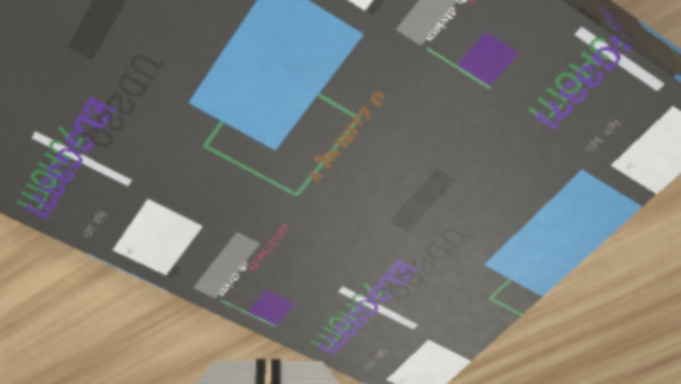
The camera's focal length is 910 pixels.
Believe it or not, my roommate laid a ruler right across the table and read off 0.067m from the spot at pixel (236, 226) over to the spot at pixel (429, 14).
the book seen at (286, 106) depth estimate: 0.197m
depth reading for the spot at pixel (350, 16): 0.186m
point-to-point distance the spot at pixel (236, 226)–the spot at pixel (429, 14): 0.067m
